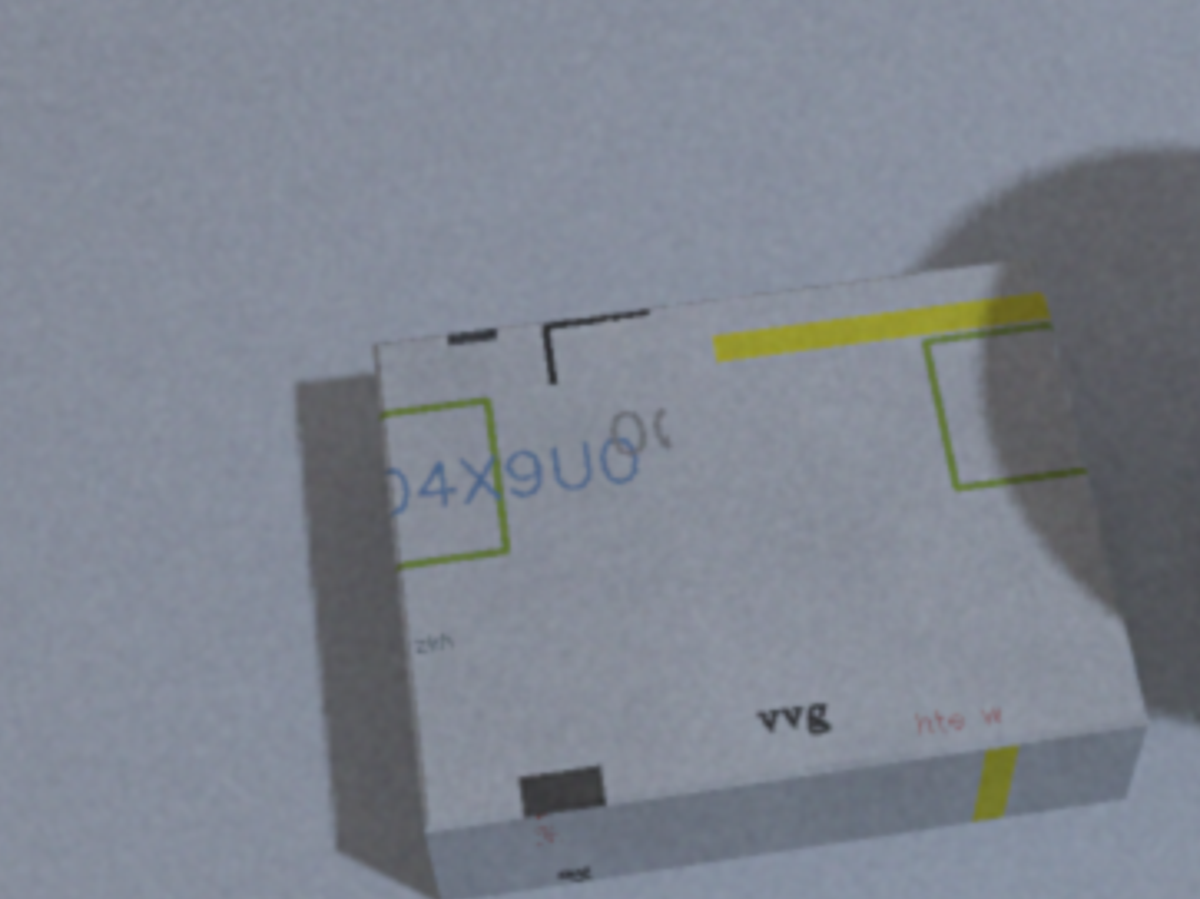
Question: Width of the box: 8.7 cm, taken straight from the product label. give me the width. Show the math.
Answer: True span = 8.7 cm (your figure)
There's nothing to calculate: the width is 8.7 cm.
